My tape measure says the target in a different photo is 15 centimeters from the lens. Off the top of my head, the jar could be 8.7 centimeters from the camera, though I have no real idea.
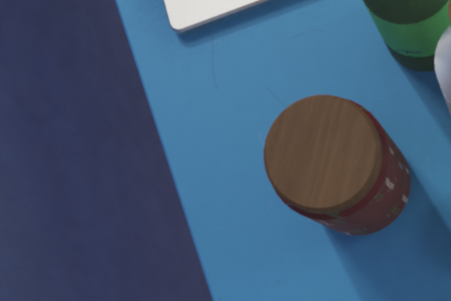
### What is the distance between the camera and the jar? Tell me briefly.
Estimated at 54.5 centimeters.

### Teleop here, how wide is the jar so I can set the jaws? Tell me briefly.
Maybe 7.2 centimeters.

